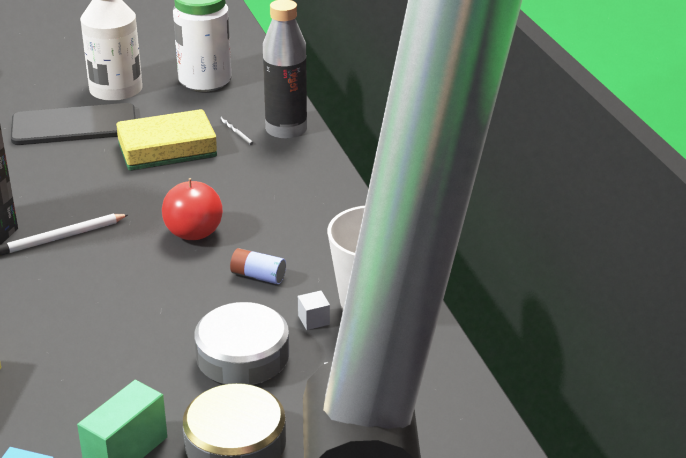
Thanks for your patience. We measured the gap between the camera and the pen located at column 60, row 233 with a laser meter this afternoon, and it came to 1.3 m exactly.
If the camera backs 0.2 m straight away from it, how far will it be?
That would be 1.5 m.
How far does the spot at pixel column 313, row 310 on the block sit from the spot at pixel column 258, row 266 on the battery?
I get 0.092 m.
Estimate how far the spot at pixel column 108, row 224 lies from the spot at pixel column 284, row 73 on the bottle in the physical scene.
It comes to 0.278 m.
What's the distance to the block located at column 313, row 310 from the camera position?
1.172 m.
